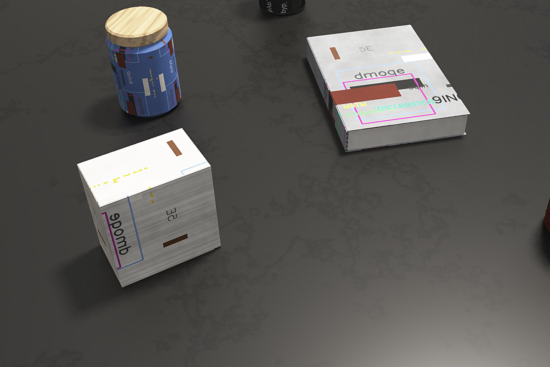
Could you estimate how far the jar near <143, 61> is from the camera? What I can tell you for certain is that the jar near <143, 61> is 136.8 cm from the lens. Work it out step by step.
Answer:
Depth ≈ 136.8 cm (your figure)
There's nothing to calculate: the depth is 136.8 cm.
